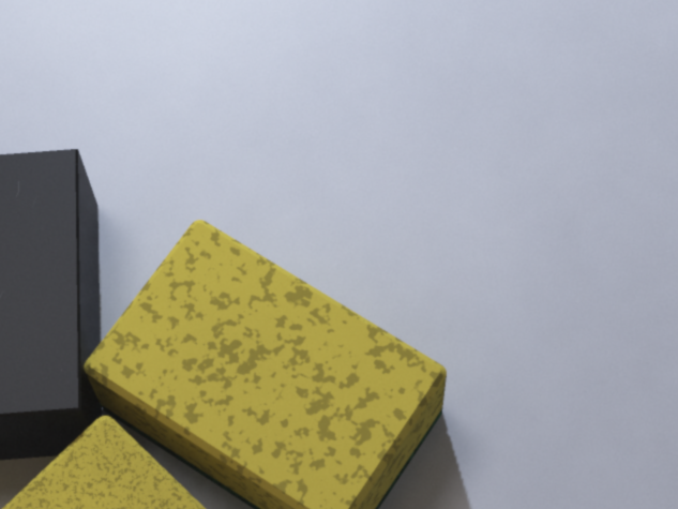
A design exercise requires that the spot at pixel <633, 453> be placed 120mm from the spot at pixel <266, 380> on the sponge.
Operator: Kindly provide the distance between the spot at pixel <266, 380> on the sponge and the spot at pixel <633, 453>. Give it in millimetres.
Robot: 123
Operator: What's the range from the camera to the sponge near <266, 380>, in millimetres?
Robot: 509
